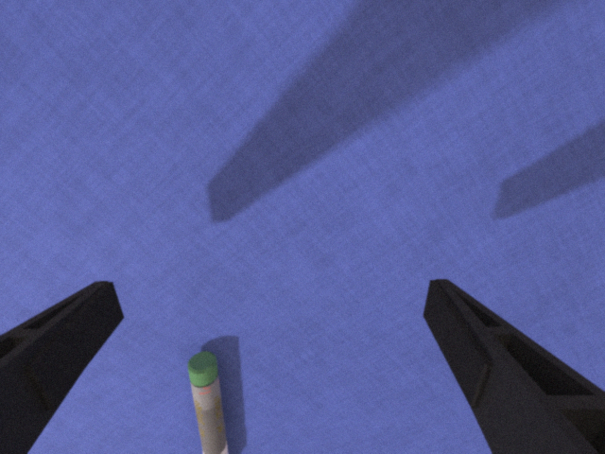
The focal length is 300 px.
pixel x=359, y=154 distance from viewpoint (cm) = 10
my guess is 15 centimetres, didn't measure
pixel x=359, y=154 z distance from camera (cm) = 10
